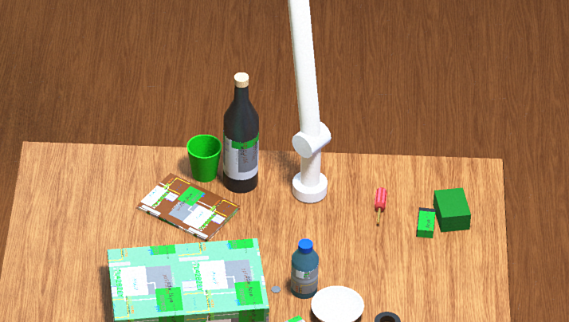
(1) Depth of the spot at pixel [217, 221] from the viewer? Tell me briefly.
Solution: 16.9 feet or so.
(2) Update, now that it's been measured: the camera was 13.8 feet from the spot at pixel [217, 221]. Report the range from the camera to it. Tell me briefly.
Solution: 13.8 feet from the camera.
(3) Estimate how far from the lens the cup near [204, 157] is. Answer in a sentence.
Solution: It's 13.9 feet away.
